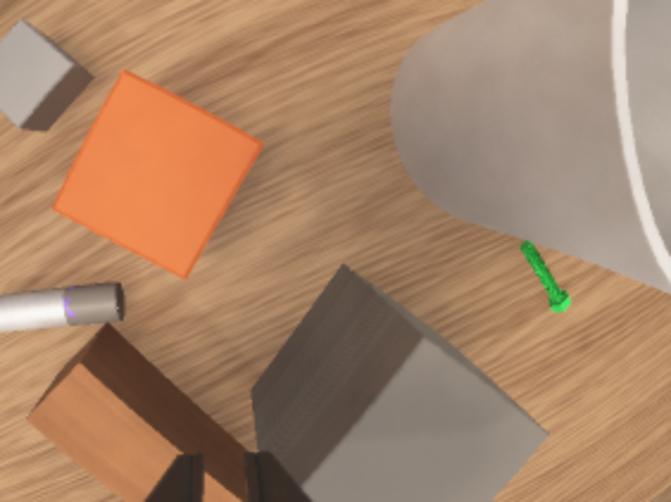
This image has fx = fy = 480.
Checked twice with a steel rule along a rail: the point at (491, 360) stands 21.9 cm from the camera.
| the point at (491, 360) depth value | 21.9 cm |
